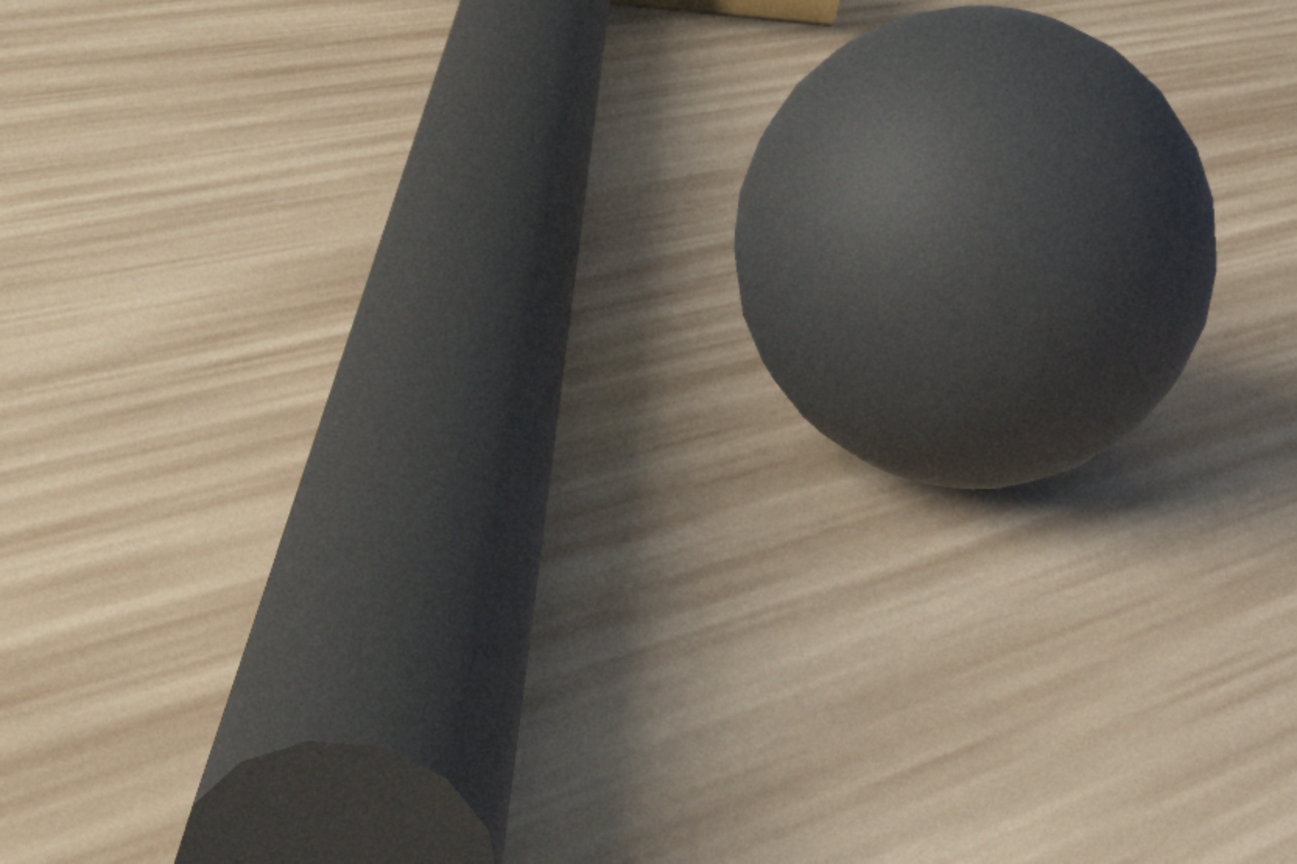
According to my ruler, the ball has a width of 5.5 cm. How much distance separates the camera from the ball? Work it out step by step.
Real span ≈ 5.5 cm, as given
Opposite edges: (774, 380), (1174, 113)
Span in pixels = √((1174 − 774)² + (380 − 113)²) = 481 px
Focal length ≈ 2350 px
Distance from the camera = focal length × real span / span in pixels = 2350 × 5.5 / 481 = 26.9 cm
